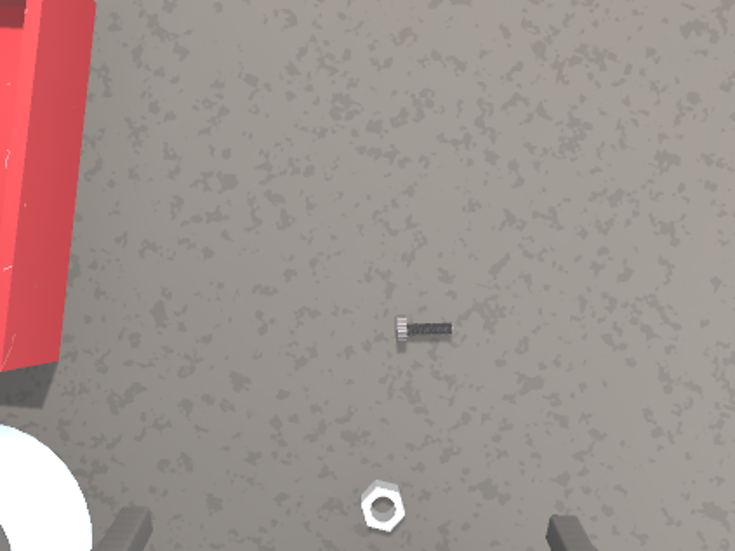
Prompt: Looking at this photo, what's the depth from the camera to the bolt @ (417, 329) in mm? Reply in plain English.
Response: Somewhere near 192mm.

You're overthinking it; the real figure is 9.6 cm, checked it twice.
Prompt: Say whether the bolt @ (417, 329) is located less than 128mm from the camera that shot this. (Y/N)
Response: Y

